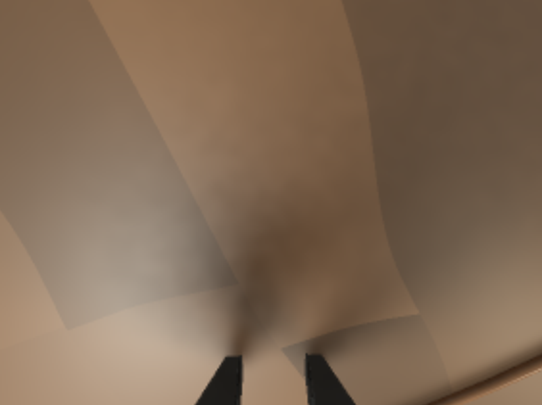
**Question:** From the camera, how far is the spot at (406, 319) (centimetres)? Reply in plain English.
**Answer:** Approximately 13.6 cm.

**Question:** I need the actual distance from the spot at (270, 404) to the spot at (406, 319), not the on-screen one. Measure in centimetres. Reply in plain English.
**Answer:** It comes to 5.8 cm.

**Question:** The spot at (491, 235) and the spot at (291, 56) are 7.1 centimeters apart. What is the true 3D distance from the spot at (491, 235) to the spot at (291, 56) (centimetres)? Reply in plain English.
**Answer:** From what you told me, 7.1 cm.

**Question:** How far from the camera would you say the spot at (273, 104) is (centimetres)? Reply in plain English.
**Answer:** 10.8 cm from the camera.

